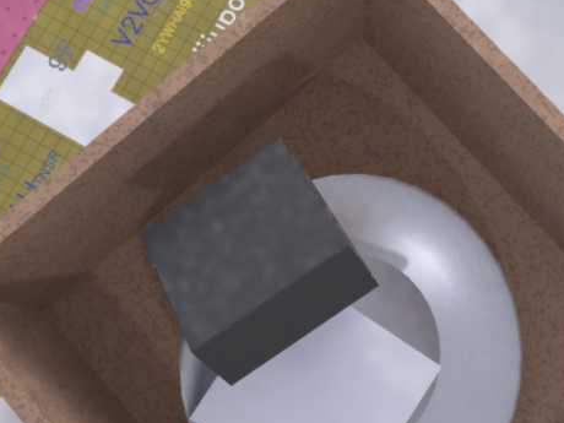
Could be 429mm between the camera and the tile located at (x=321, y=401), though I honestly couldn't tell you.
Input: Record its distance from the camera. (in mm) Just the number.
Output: 551
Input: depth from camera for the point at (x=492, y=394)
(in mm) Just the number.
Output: 623
